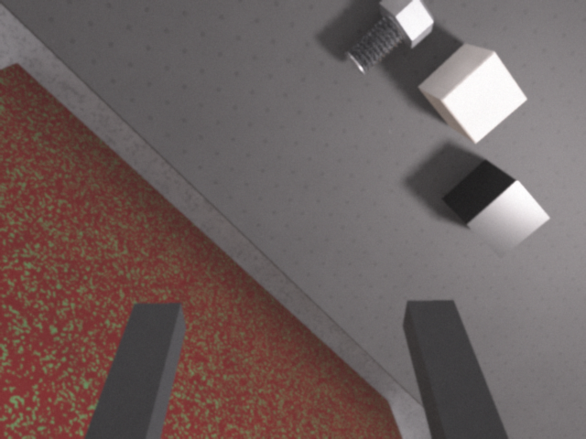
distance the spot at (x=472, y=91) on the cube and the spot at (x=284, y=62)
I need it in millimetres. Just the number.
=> 123
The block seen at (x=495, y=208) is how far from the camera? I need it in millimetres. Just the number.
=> 335
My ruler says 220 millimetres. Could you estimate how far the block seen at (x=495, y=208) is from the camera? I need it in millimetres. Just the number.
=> 220
